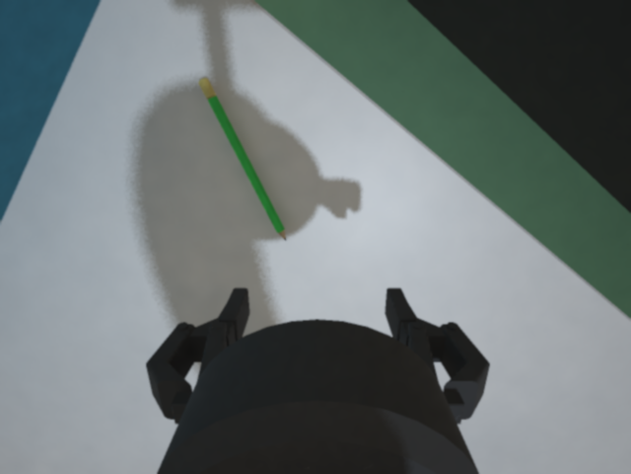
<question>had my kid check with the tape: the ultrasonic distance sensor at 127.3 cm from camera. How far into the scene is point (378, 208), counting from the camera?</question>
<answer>27.4 cm</answer>
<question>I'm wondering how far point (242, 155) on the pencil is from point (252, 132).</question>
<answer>1.9 cm</answer>
